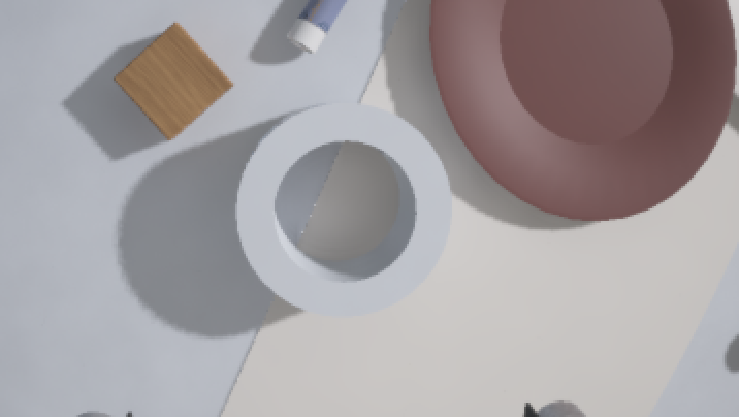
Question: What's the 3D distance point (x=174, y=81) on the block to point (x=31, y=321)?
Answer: 7.2 inches

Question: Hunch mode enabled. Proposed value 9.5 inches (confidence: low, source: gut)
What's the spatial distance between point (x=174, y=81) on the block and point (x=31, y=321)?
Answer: 7.2 inches

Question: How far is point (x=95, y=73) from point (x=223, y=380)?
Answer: 8.2 inches

